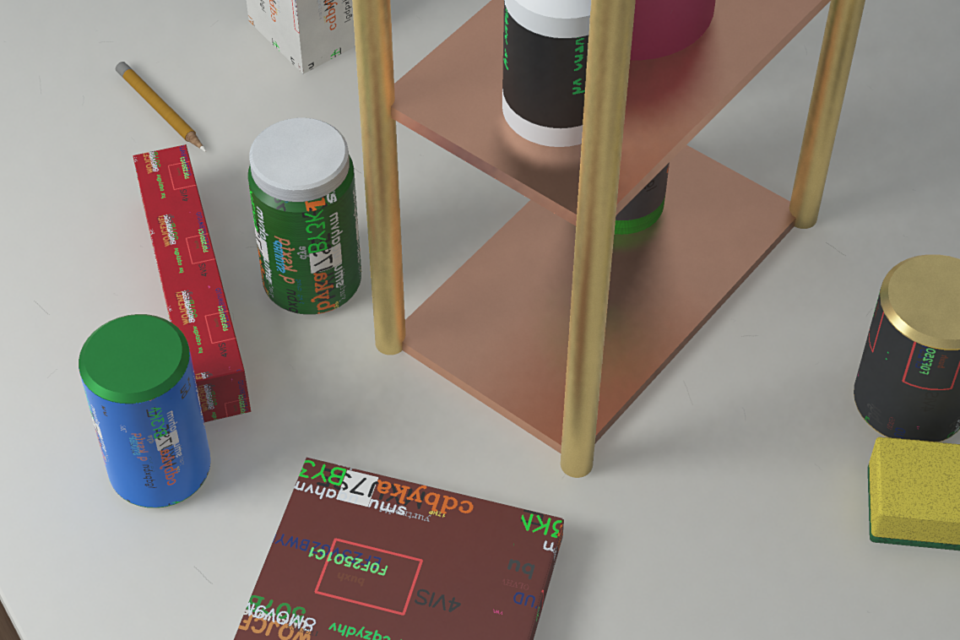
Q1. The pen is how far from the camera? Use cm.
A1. 137.9cm.

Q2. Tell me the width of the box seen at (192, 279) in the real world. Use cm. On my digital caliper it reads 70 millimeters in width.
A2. 7cm.

